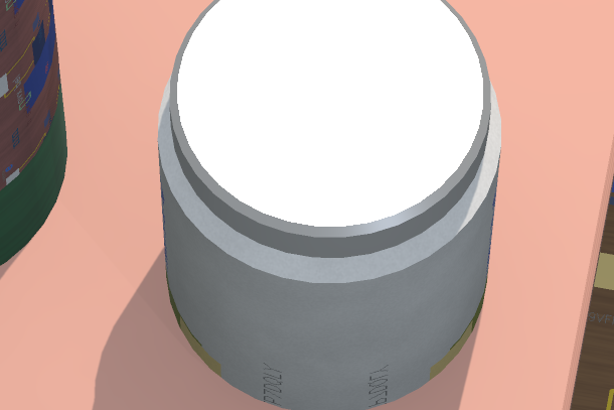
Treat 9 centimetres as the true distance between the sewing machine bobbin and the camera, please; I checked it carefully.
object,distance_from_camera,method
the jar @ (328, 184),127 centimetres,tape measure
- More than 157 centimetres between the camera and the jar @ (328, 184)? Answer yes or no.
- No.
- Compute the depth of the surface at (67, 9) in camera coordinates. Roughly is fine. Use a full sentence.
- Along the camera's viewing axis, the surface at (67, 9) is 147 centimetres out.
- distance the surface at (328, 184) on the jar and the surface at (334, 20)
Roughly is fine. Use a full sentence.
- As the crow flies, the surface at (328, 184) on the jar to the surface at (334, 20) is 6 centimetres.
